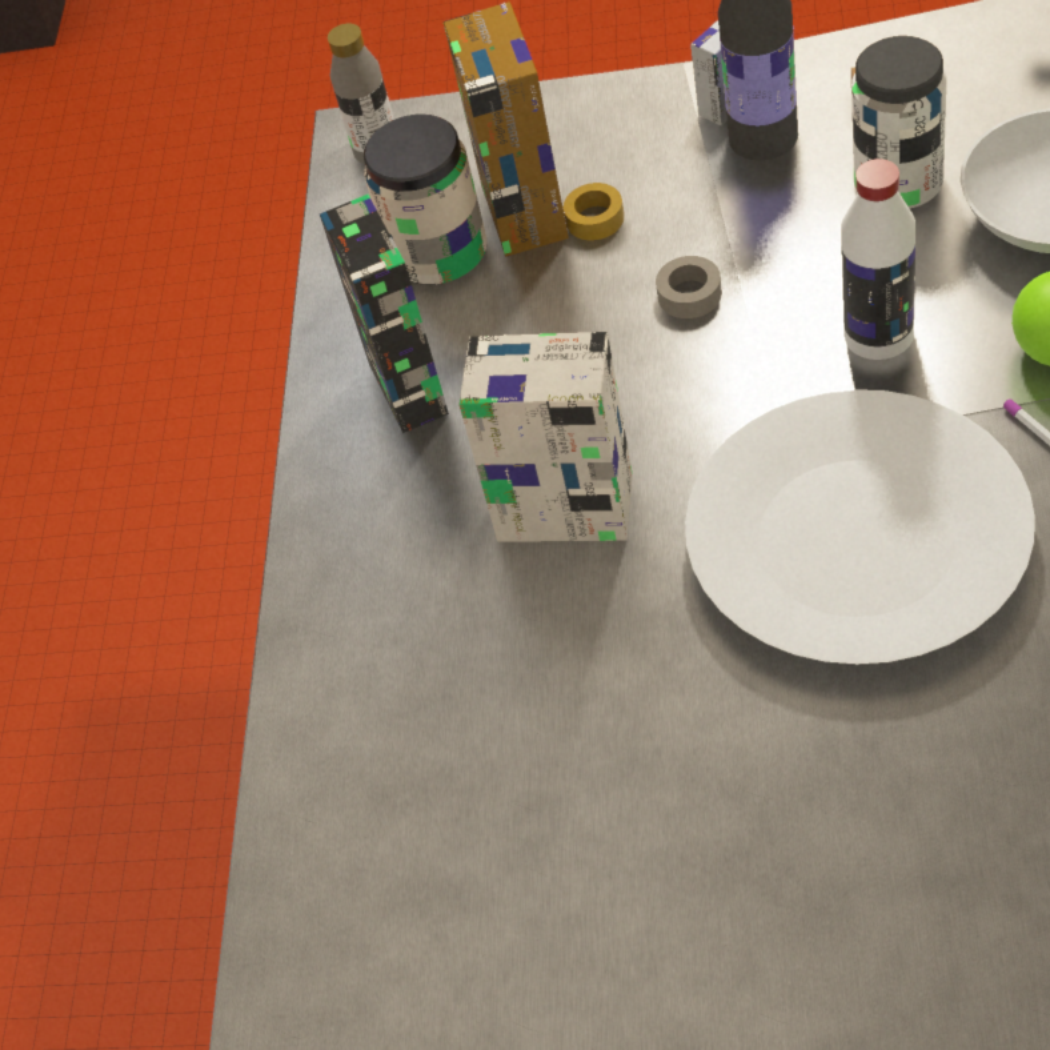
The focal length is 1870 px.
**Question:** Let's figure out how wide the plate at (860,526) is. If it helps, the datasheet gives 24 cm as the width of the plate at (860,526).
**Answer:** It's 24 cm, as stated.

